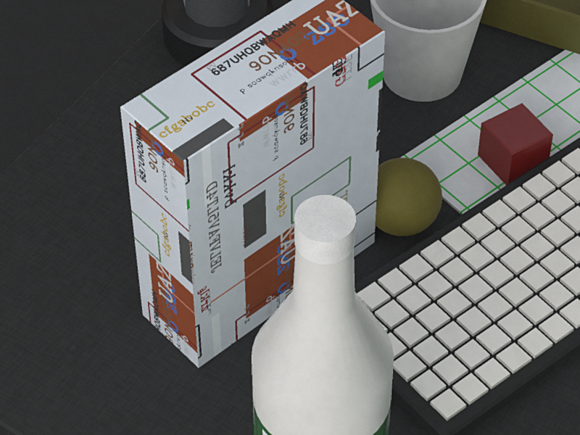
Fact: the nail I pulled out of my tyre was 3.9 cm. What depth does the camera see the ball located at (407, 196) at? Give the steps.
True span ≈ 4.5 cm
Opposite edges: (377, 195), (441, 199)
Span in pixels = √((441 − 377)² + (199 − 195)²) = 64 px
Focal length ≈ 1830 px
Distance from the camera = focal length × true span ÷ span in pixels = 1830 × 4.5 ÷ 64 = 128.7 cm
